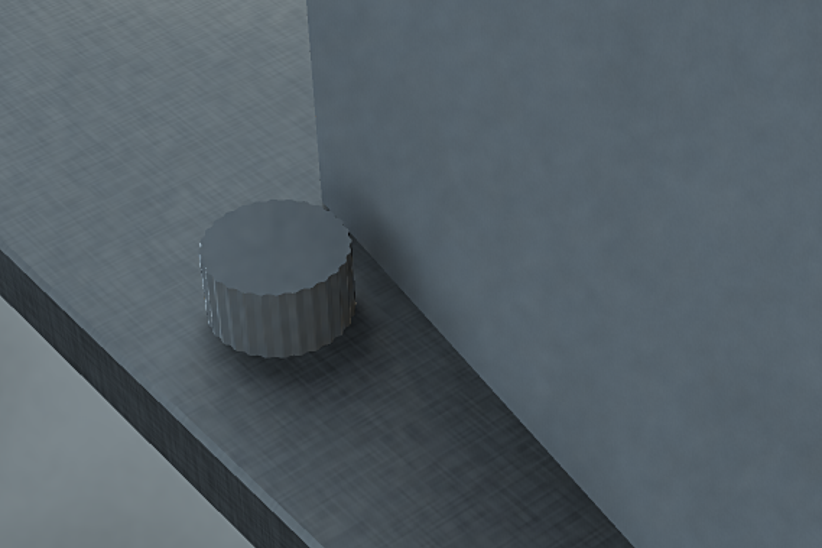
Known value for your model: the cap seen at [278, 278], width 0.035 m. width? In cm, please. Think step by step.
Physical span ≈ 3.5 cm (given)
So the width is 3.5 cm.
